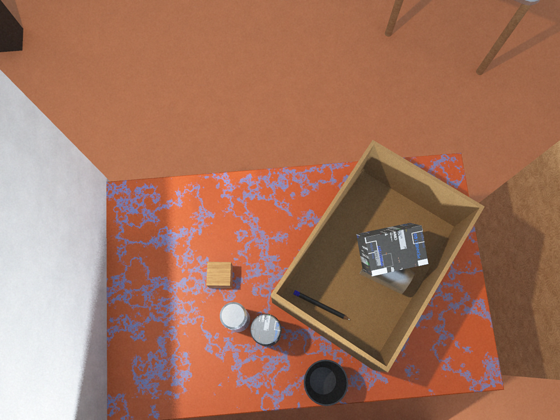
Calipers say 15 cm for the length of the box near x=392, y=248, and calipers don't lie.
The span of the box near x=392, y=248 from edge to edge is 10 cm.
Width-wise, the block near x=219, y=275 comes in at 6 cm.
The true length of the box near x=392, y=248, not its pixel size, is 15 cm.
